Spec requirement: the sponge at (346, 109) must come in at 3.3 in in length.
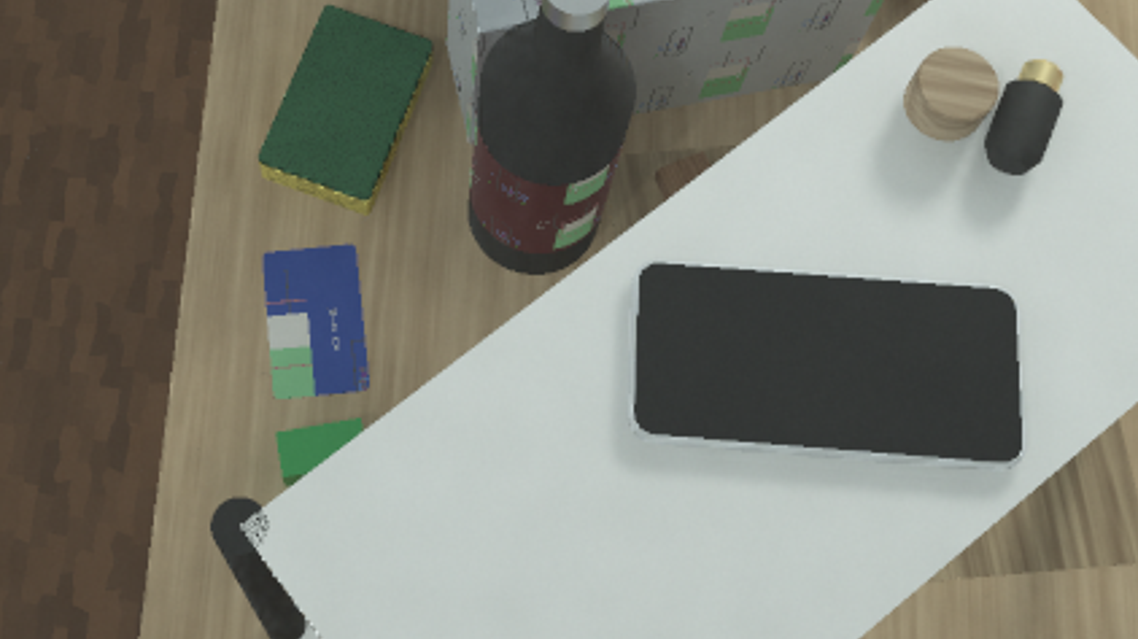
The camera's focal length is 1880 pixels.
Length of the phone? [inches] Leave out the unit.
5.9
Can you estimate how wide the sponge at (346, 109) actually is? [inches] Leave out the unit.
2.8
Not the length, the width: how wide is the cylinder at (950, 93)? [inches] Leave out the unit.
1.2
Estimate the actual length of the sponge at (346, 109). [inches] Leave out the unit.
4.3
